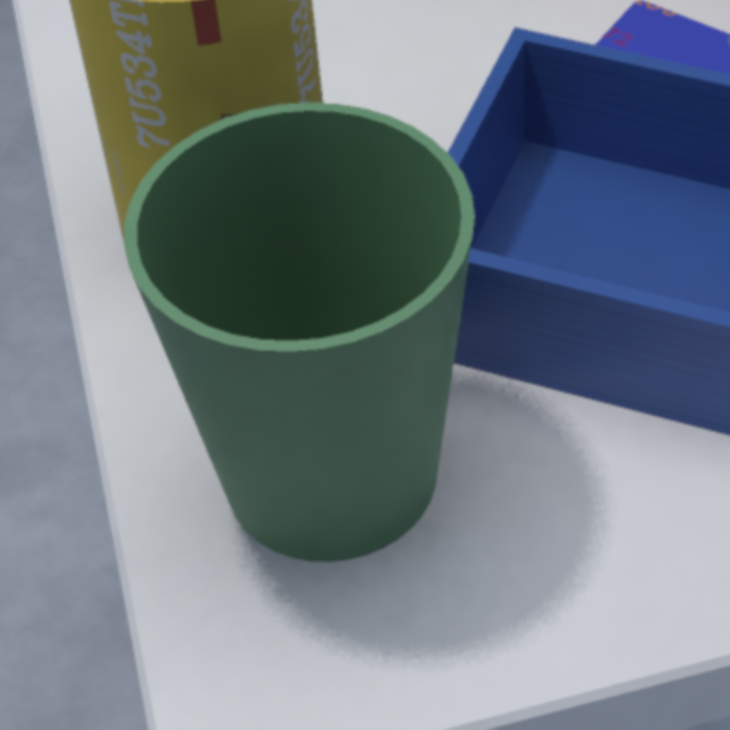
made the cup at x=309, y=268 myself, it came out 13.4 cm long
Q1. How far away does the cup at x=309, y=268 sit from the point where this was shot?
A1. 59.6 cm

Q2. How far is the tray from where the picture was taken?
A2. 68.6 cm

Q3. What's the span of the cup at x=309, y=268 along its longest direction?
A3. 13.4 cm

